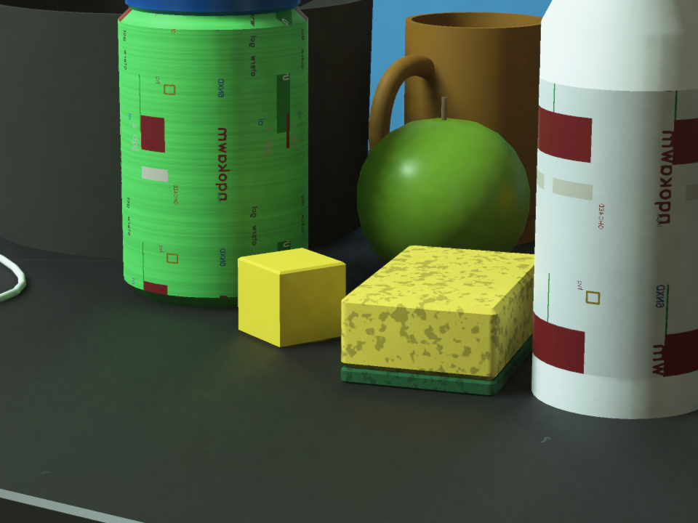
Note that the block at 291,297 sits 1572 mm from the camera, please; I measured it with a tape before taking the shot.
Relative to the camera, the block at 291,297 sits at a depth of 1572 mm.
